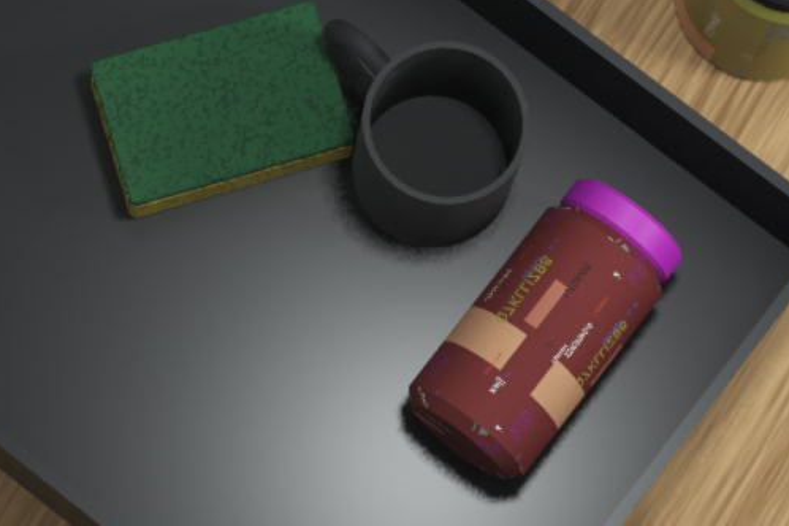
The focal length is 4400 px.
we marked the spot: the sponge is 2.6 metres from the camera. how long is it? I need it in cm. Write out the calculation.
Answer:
Depth ≈ 260.0 cm (as stated)
Edge pixels: (108, 141), (337, 75)
Size in pixels = √((337 − 108)² + (141 − 75)²) = 238 px
Physical size = depth × size in pixels / focal length = 260.0 × 238 / 4400 = 14.1 cm
